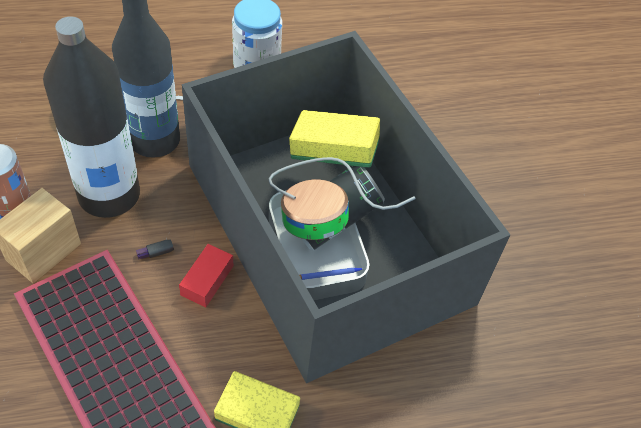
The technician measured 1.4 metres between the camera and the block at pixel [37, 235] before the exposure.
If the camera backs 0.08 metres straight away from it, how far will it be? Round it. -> That would be 1.48 metres.
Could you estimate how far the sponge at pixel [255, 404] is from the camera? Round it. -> 1.33 metres from the camera.
